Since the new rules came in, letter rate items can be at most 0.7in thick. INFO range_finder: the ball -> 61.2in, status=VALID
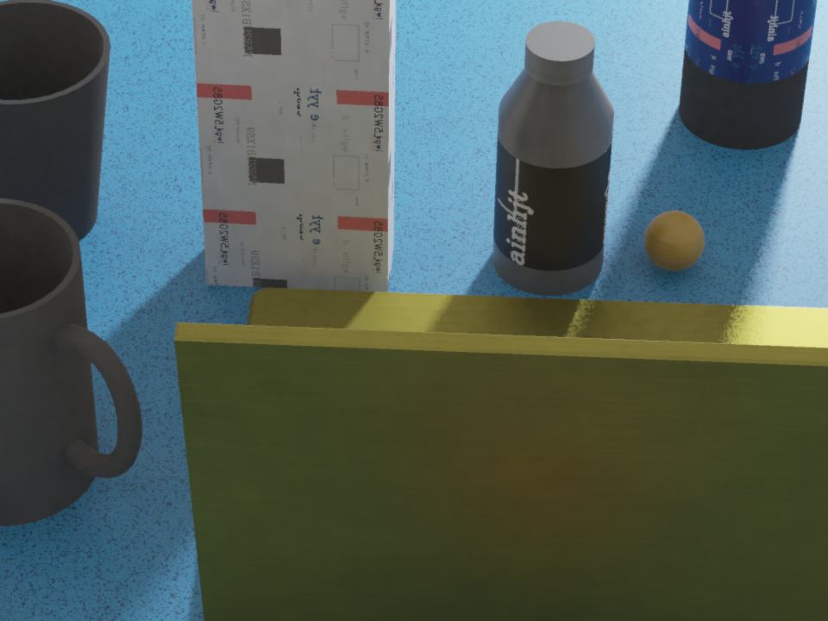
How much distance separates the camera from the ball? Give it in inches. 61.2in.
